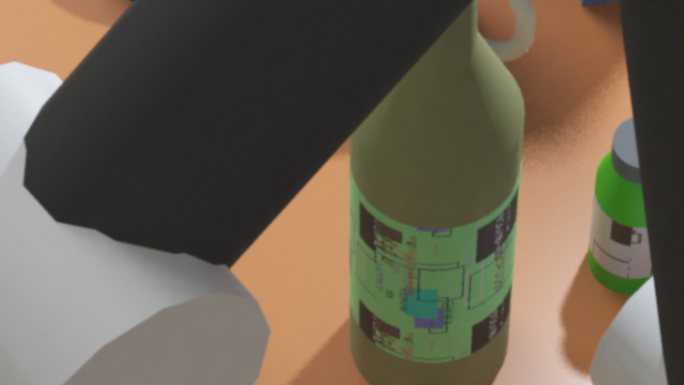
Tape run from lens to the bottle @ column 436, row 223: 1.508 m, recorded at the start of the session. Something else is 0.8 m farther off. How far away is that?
2.308 m
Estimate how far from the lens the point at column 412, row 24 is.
About 1.03 m
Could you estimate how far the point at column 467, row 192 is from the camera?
About 1.492 m
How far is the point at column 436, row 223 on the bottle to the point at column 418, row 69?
About 0.084 m
